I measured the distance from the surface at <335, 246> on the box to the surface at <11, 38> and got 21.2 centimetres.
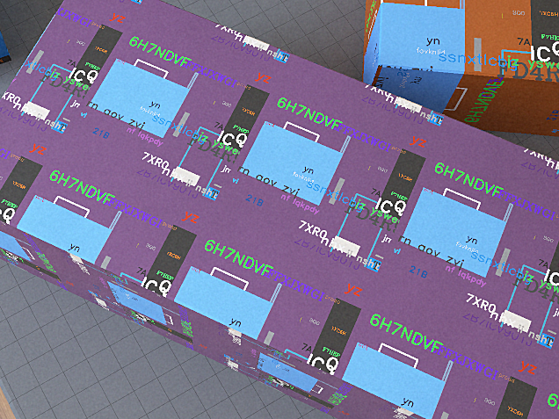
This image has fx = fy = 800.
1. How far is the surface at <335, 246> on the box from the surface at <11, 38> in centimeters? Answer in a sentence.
It comes to 21.2 centimeters.
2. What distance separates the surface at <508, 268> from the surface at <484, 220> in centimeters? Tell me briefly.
1.9 centimeters
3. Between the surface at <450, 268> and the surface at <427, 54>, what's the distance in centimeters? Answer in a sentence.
I get 10.6 centimeters.
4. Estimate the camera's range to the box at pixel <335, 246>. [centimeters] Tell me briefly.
27.9 centimeters from the camera.
